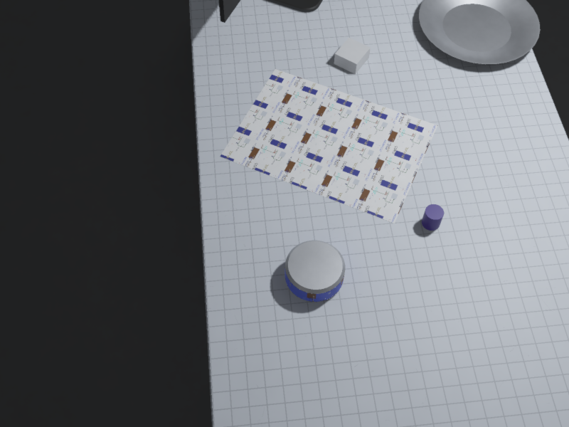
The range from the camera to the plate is 131.7 cm.
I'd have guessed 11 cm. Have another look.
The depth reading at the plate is 131.7 cm.
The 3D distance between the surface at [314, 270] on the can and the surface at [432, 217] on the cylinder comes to 19.9 cm.
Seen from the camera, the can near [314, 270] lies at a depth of 101.3 cm.
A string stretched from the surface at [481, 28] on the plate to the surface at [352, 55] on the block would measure 25.8 cm.
